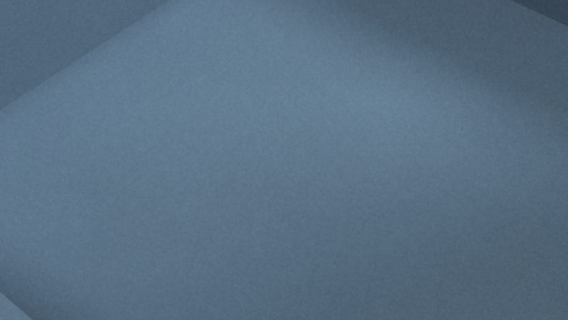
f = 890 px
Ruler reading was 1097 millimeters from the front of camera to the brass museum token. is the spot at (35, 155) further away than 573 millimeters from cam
Nope.

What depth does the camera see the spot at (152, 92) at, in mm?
386

